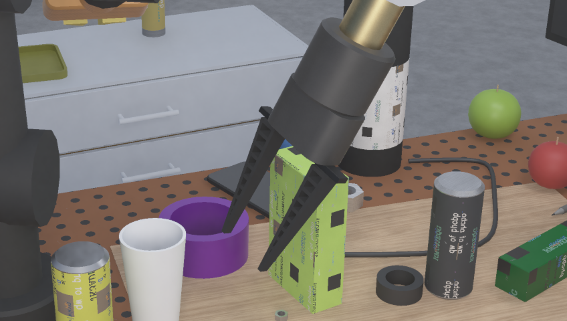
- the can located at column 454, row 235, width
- approximately 5.2 centimeters
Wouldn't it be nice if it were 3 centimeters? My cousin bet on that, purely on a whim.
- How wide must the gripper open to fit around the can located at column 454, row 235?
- approximately 5.2 centimeters
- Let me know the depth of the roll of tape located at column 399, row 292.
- approximately 115.1 centimeters
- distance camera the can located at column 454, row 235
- approximately 112.9 centimeters
